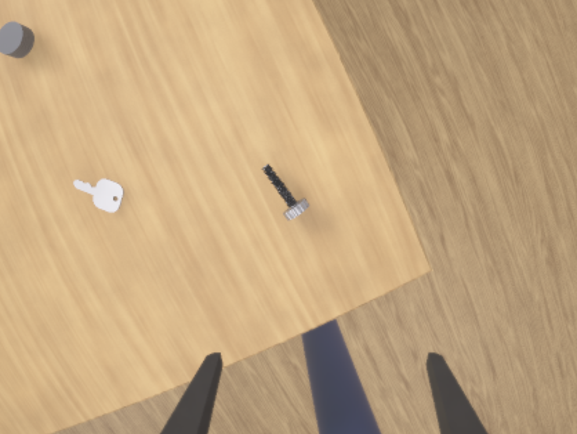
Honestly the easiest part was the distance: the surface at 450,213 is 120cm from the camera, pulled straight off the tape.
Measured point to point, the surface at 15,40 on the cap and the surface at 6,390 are 29.4cm apart.
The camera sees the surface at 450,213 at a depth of 120cm.
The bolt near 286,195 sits 29.2cm from the camera.
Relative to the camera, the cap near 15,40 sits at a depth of 26.1cm.
